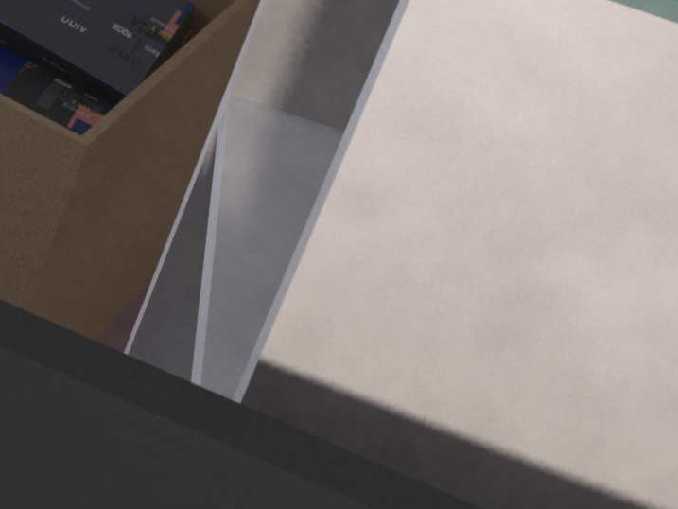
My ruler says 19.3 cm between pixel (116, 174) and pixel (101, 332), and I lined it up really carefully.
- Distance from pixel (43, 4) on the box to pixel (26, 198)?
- 36.6 cm
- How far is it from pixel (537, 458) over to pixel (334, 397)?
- 6.3 cm
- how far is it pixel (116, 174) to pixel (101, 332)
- 19.3 cm
